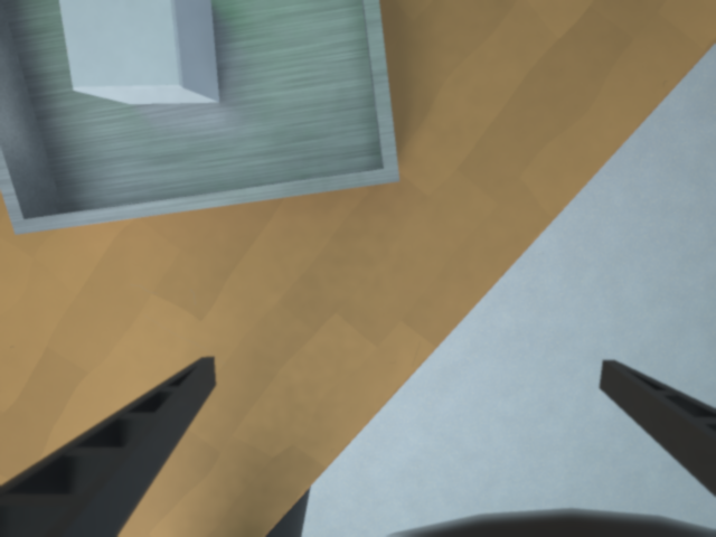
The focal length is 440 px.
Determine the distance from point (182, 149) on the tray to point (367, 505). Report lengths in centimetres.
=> 131.6 cm.
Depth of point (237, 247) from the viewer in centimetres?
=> 21.9 cm.
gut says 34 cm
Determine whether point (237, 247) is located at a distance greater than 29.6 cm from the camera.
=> No.
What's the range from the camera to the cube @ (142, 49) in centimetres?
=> 15.7 cm.
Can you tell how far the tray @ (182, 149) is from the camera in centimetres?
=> 20.5 cm.
